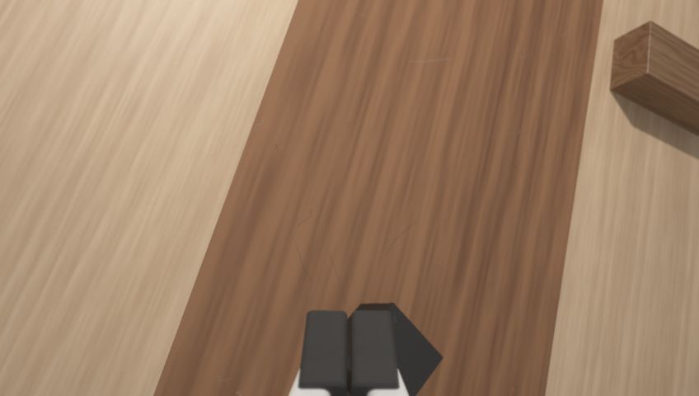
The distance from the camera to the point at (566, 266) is 33cm.
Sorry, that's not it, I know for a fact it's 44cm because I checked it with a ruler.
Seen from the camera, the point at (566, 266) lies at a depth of 44cm.
